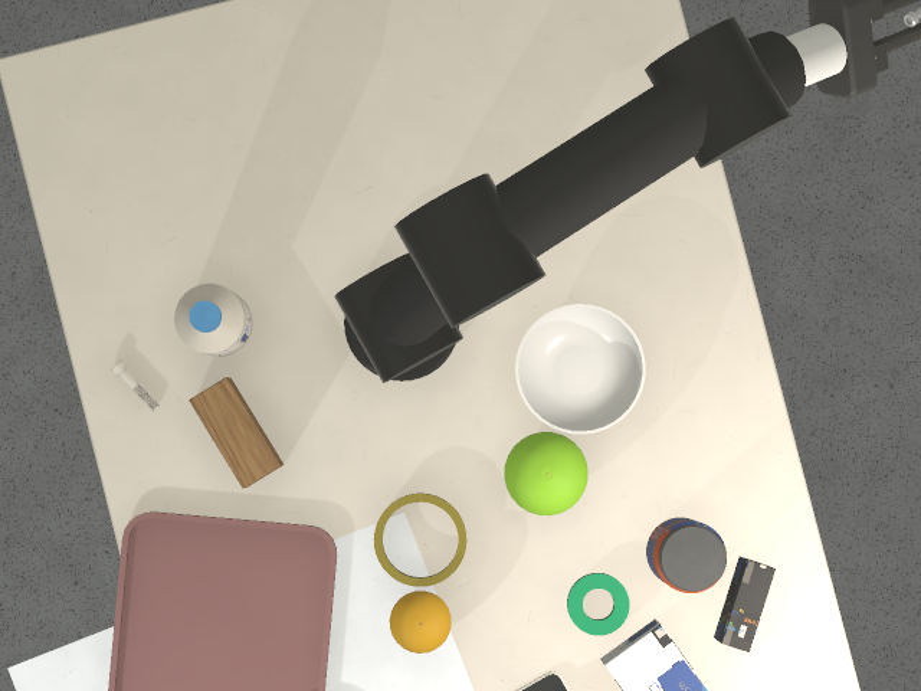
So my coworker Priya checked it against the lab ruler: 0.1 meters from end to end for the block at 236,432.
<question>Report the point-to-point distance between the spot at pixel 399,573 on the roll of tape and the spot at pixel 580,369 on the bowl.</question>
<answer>0.3 meters</answer>
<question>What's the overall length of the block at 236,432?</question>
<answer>0.1 meters</answer>
